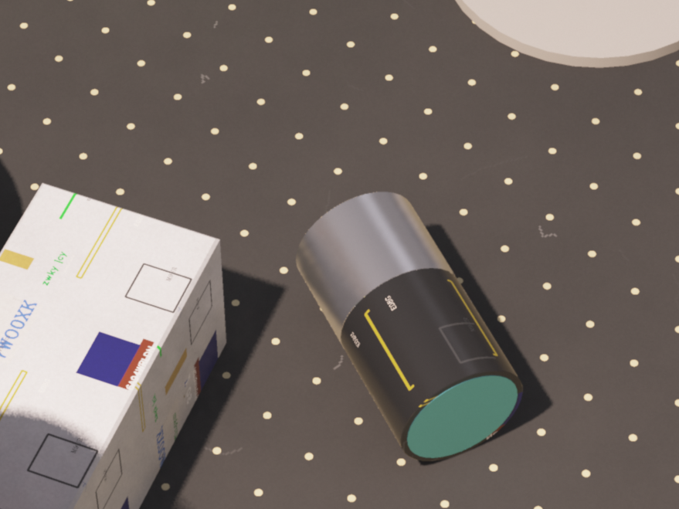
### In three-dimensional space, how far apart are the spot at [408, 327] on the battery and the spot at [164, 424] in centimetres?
6.3

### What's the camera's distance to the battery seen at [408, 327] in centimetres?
65.4

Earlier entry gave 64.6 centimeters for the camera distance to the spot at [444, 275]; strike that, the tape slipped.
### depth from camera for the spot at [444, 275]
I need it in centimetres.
66.7

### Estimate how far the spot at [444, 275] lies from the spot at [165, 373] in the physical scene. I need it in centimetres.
7.4

